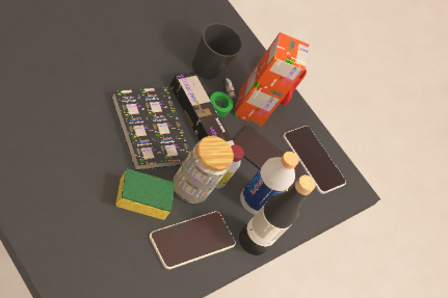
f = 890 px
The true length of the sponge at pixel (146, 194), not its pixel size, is 0.1 m.
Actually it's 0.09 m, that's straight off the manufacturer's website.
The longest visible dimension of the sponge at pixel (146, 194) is 0.09 m.
